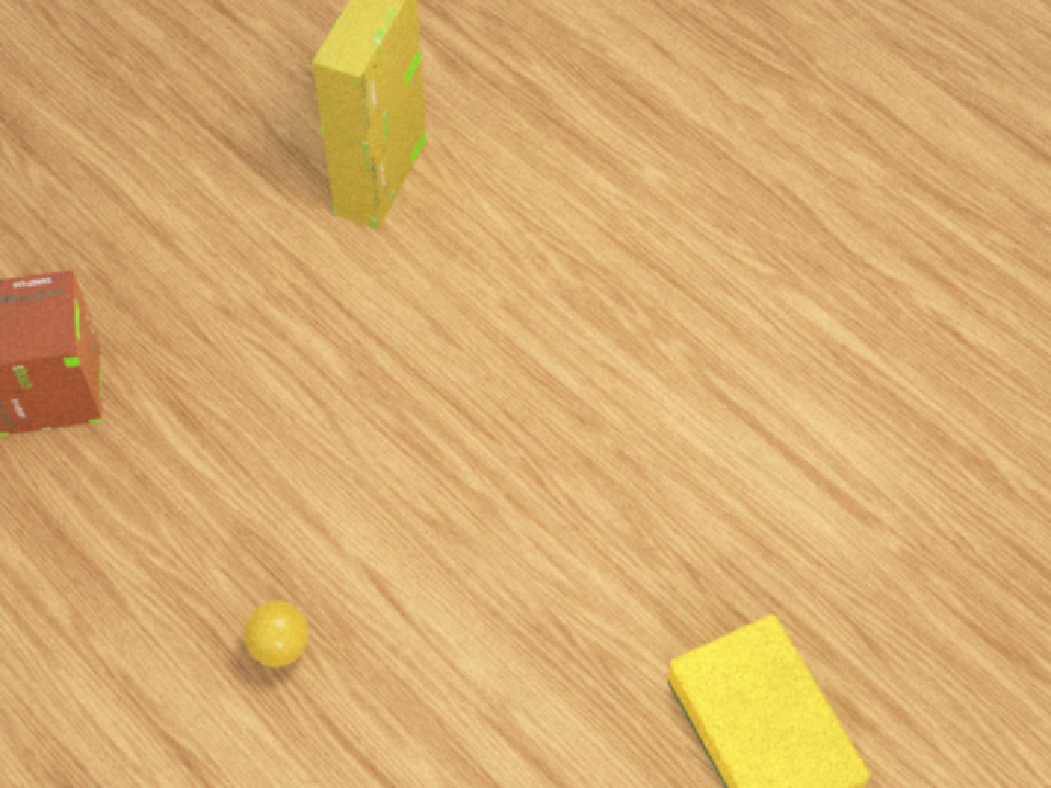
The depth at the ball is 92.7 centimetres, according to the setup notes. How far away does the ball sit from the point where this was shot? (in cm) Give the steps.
Depth ≈ 92.7 cm (your figure)
No estimate is needed, so the answer is 92.7 cm.
